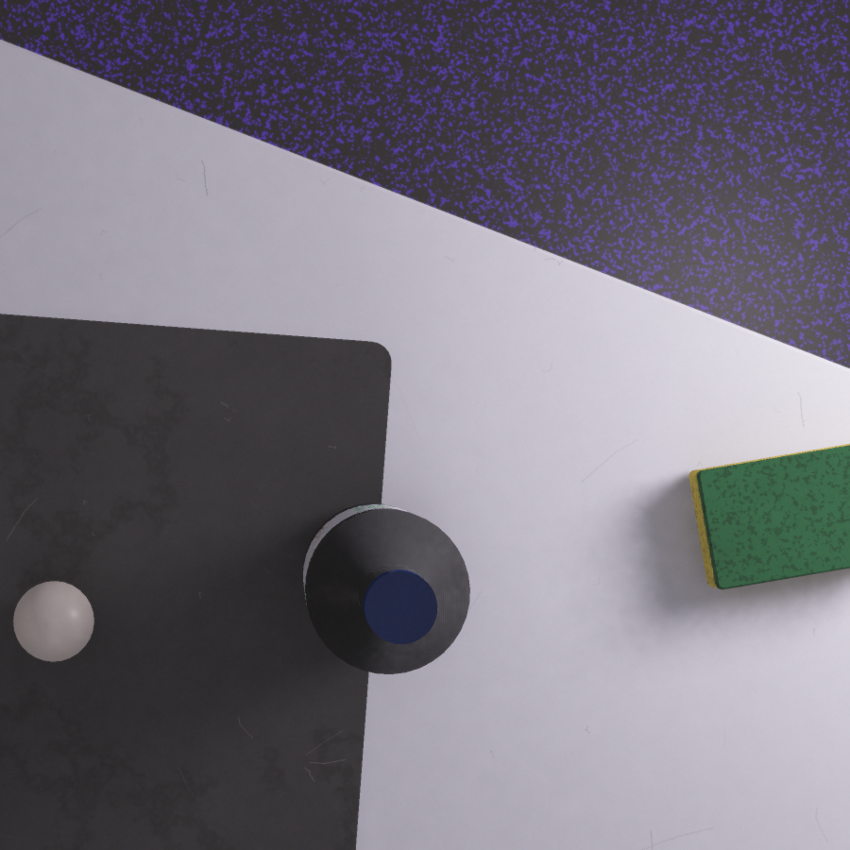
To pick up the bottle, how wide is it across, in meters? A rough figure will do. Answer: 0.08 m
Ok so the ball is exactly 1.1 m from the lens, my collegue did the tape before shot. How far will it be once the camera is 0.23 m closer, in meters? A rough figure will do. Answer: 0.87 m
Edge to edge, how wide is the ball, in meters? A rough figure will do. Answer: 0.04 m
